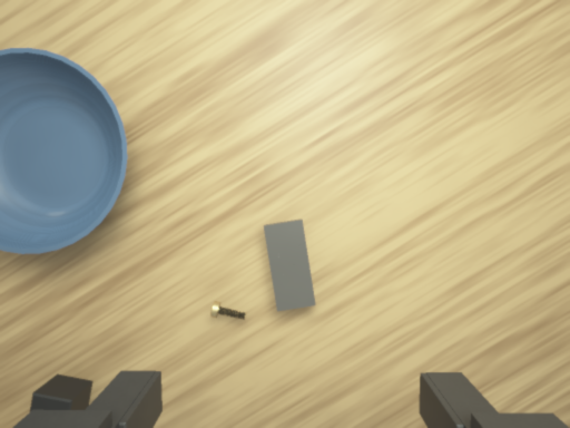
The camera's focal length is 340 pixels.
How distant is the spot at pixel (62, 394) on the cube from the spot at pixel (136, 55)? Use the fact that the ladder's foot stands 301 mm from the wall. 238 mm
